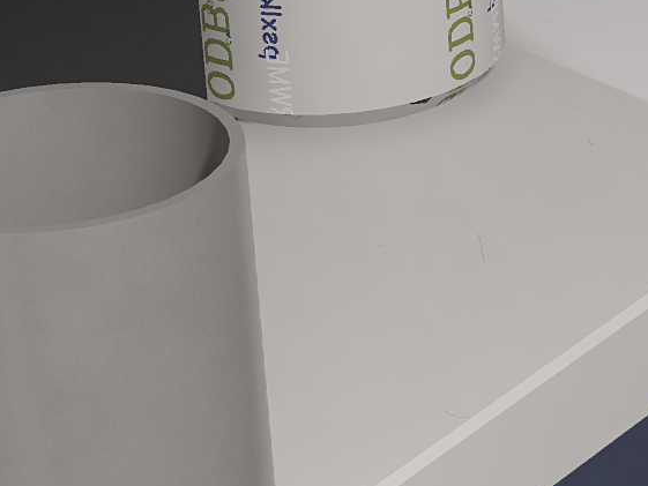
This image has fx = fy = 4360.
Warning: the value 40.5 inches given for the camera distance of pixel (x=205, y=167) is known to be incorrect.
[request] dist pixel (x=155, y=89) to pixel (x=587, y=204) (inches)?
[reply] I'd say 6.9 inches.
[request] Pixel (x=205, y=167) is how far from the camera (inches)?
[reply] Depth: 35 inches.
